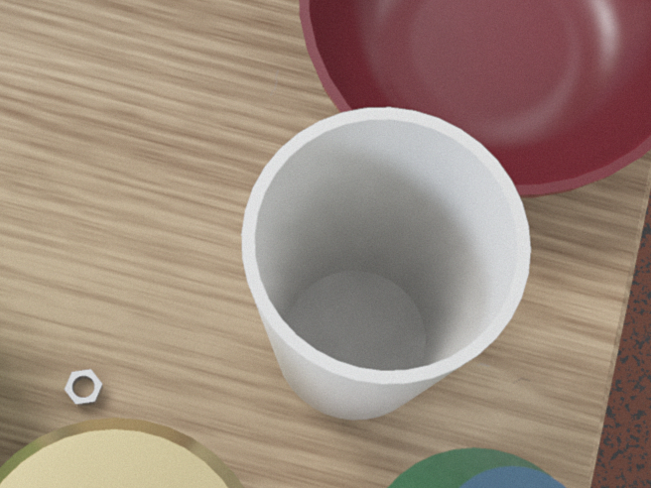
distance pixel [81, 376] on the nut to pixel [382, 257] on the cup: 9.6 cm
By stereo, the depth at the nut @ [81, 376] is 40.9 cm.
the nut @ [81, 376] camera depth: 40.9 cm
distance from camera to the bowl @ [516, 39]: 44.5 cm
